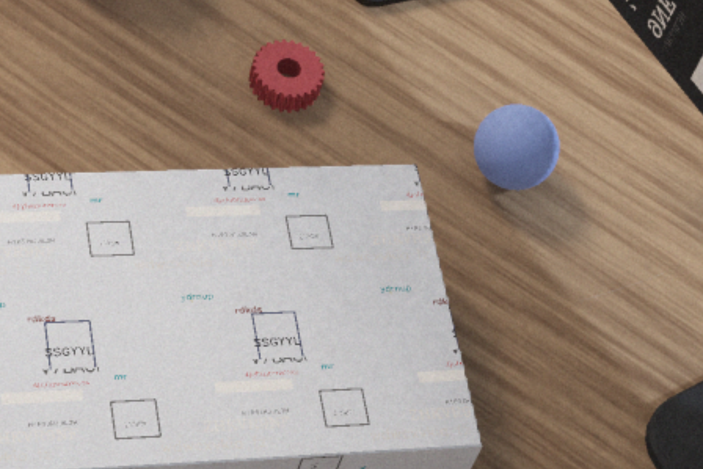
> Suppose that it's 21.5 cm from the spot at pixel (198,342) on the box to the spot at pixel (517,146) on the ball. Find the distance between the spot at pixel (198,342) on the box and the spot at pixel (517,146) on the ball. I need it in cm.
21.5 cm
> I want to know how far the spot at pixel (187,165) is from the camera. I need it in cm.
approximately 112 cm
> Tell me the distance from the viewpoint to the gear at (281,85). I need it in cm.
approximately 114.4 cm
